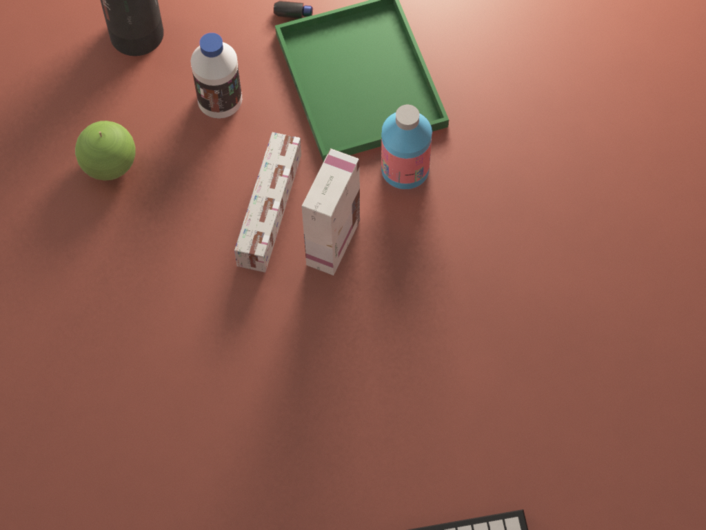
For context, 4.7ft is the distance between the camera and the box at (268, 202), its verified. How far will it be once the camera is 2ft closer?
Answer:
Going by the figure you gave, it's 2.7ft.
